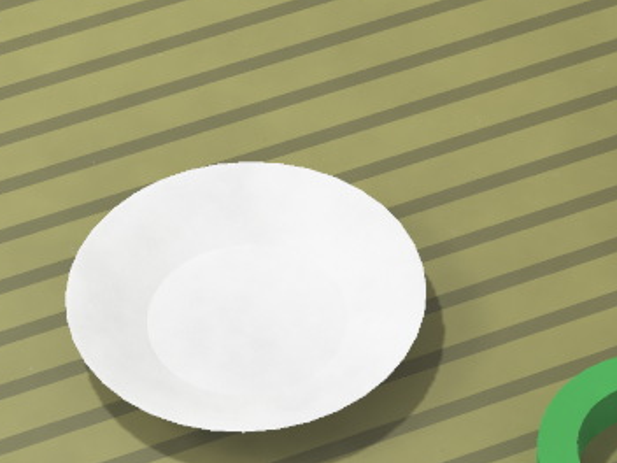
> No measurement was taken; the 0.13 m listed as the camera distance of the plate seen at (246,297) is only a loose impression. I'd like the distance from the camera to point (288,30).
Approximately 1.55 m
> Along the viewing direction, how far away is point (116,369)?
Approximately 1.38 m
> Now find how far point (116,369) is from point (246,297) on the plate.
Approximately 0.08 m
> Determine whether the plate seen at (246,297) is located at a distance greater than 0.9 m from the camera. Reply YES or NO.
YES
